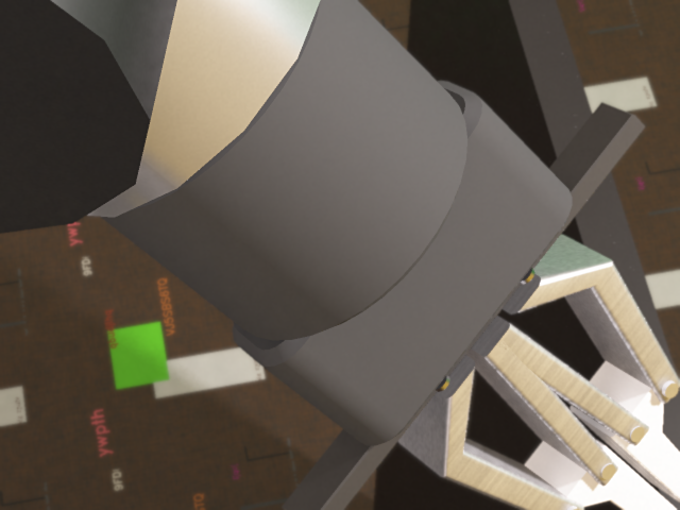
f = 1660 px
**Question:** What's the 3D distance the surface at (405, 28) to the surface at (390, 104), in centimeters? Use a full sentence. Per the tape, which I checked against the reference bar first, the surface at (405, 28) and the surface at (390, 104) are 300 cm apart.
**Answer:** A string stretched from the surface at (405, 28) to the surface at (390, 104) would measure 300 cm.

